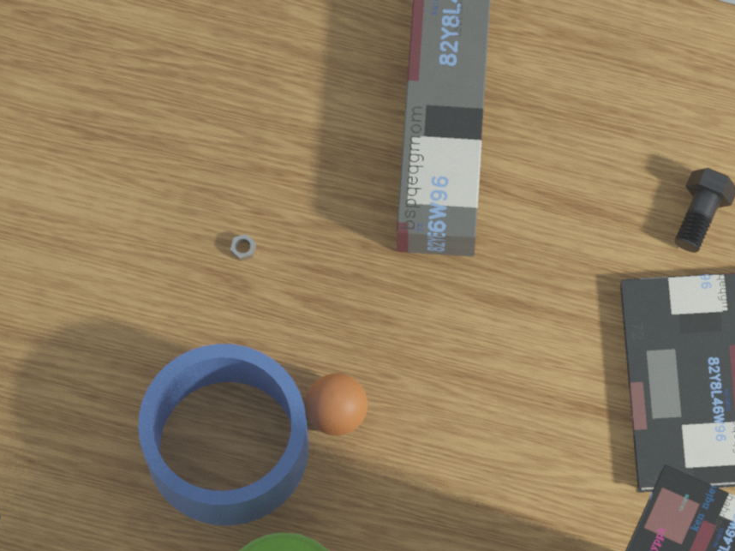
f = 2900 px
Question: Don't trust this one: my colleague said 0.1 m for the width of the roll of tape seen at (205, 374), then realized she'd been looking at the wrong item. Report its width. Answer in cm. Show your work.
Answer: Depth ≈ 158.7 cm
Opposite edges: (146, 460), (303, 408)
Size in the image = sqrt((303 - 146)^2 + (460 - 408)^2) = 165 px
Physical size = depth * size in the image / focal length = 158.7 * 165 / 2900 = 9.0 cm
